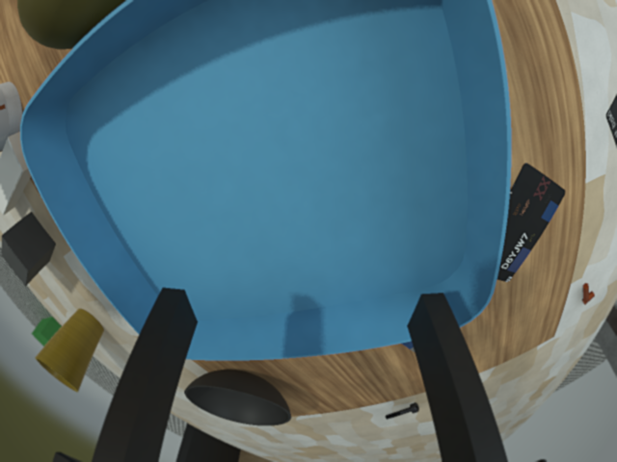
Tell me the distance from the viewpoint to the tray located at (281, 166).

roughly 133 mm

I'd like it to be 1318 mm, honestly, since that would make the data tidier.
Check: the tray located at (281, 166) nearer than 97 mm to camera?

nope

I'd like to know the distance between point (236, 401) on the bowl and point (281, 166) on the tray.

roughly 302 mm

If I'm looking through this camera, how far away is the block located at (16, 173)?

roughly 120 mm

